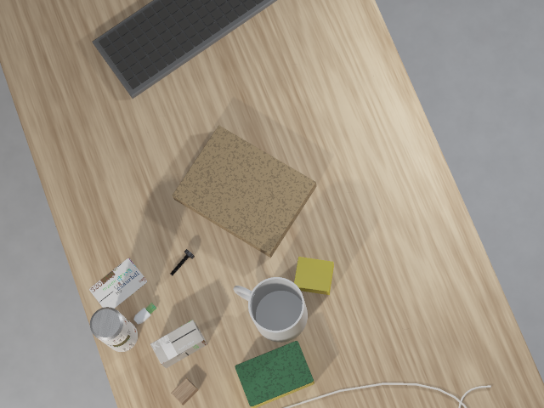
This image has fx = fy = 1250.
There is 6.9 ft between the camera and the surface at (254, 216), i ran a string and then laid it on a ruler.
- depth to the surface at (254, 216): 6.9 ft.
